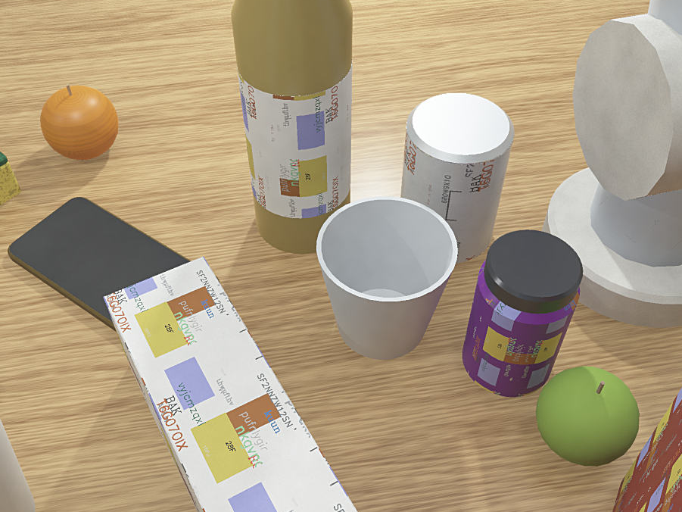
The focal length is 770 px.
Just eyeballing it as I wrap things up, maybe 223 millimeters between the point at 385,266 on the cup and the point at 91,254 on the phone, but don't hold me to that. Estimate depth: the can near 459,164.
That's 507 millimeters.
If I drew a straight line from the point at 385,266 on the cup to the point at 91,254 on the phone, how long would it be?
About 225 millimeters, straight-line.
